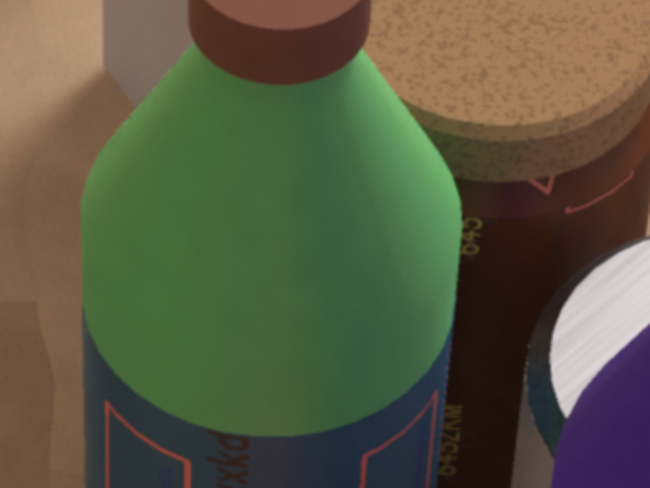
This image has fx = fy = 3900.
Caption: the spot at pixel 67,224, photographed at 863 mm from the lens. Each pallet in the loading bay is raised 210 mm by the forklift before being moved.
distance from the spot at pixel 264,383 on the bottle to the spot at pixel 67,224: 209 mm
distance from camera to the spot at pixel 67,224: 863 mm
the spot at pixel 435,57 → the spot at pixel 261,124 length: 79 mm
